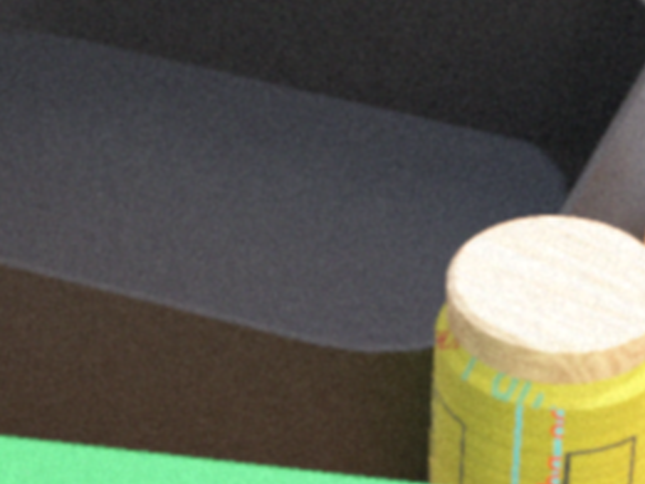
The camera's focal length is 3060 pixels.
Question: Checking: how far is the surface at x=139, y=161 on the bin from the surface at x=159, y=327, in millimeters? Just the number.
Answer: 205

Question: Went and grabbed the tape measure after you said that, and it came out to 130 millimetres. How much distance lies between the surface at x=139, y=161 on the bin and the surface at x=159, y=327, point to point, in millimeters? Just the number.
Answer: 130

